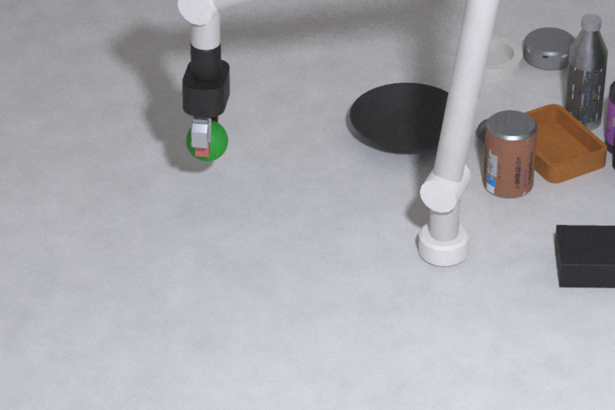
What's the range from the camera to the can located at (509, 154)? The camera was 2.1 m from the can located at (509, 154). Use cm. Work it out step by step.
Depth = 210.0 cm, as given
So the depth is 210.0 cm.
